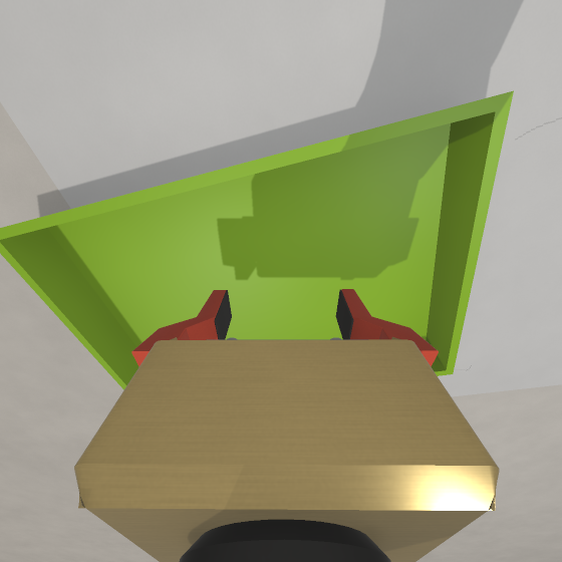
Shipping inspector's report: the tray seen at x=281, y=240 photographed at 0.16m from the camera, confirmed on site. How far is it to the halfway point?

It works out to 0.08m.

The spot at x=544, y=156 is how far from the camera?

The depth is 0.135m.

